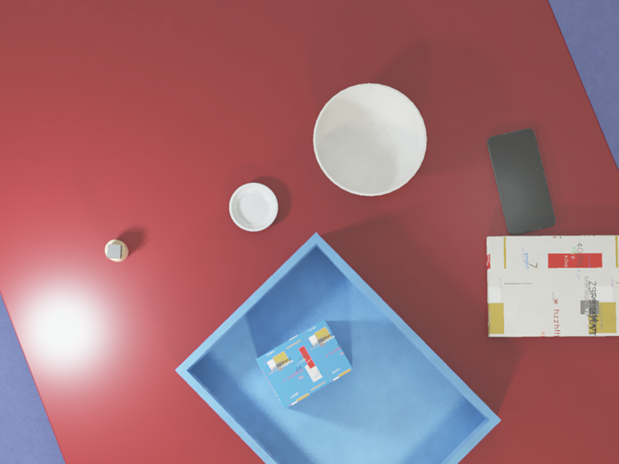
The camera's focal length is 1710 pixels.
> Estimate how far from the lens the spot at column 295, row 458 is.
About 2.67 metres.
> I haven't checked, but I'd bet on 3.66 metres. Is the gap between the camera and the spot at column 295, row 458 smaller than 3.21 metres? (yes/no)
yes
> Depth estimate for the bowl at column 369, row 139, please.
About 2.71 metres from the camera.
